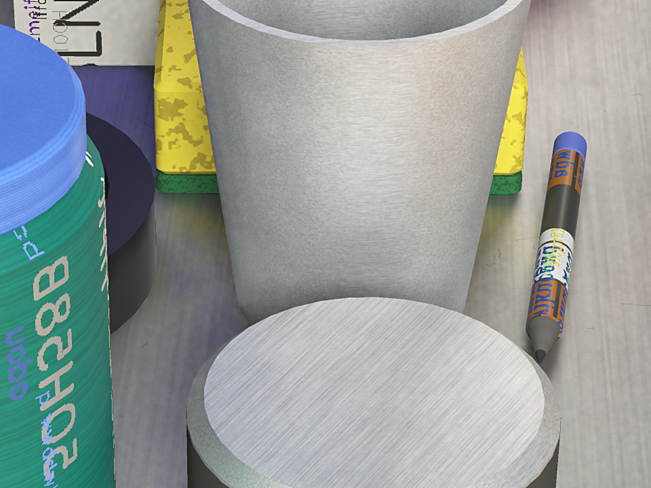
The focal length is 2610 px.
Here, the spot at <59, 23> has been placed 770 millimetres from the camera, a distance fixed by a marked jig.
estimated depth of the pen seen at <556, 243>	686 millimetres
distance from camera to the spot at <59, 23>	770 millimetres
